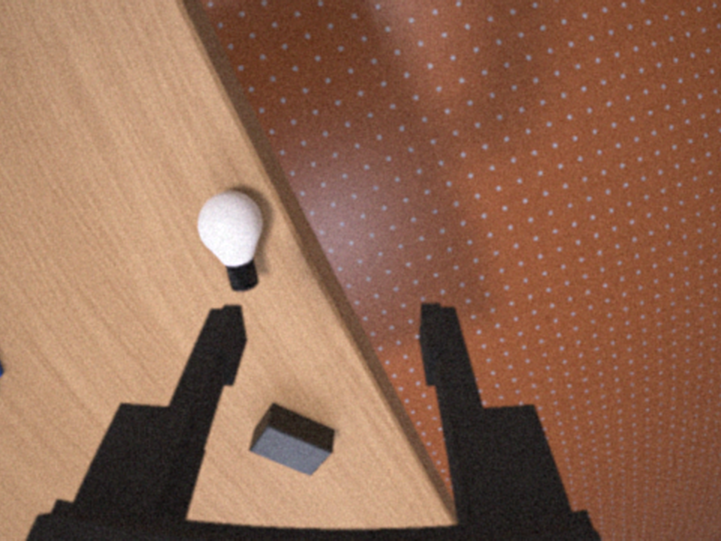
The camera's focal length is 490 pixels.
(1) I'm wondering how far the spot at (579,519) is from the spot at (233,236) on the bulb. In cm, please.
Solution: Somewhere around 16.2 centimeters.
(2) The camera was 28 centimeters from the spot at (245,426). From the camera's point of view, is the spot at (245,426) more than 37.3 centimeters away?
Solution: No.
